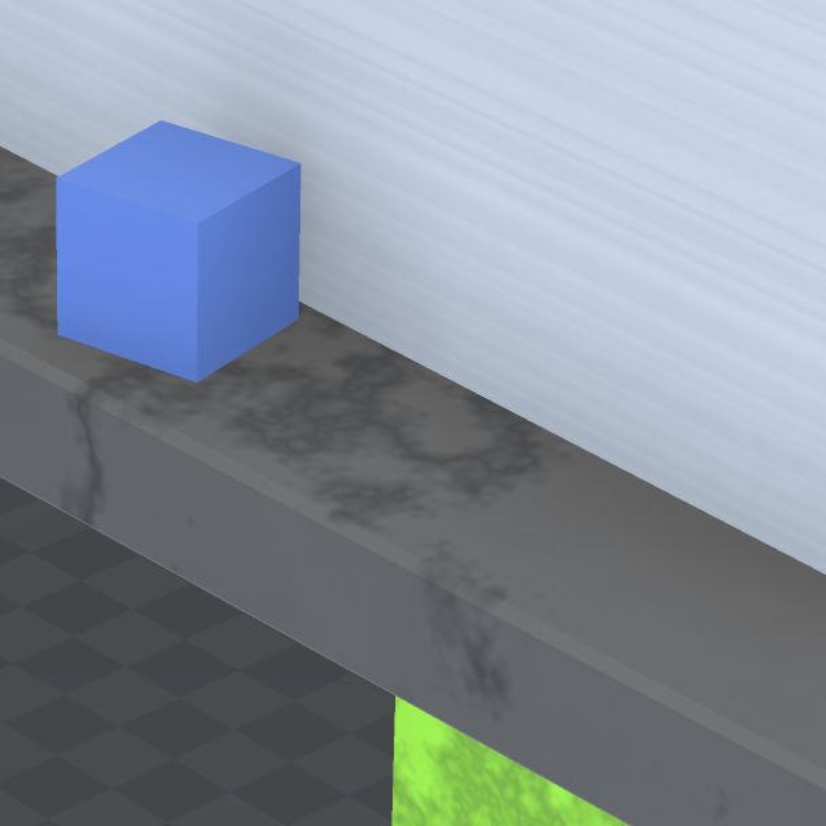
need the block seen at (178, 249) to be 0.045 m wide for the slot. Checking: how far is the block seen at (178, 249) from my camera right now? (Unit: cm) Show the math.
True size ≈ 4.6 cm
Endpoints: (57, 248), (299, 252)
Apparent size = √((299 − 57)² + (252 − 248)²) = 242 px
Focal length ≈ 4690 px
Distance from the camera = focal length × true size ÷ apparent size = 4690 × 4.6 ÷ 242 = 89.1 cm
